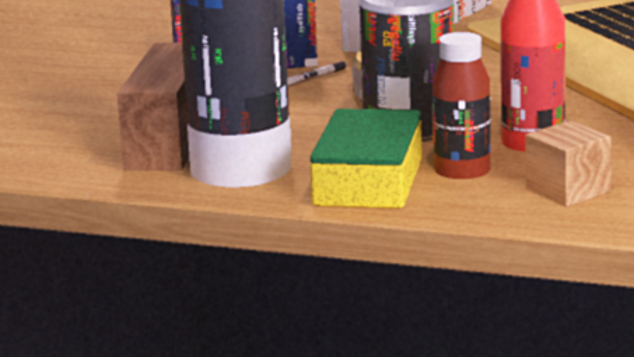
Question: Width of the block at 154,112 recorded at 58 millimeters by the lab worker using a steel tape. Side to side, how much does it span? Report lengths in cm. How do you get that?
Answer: Actual size = 5.8 cm (given)
So the width is 5.8 cm.
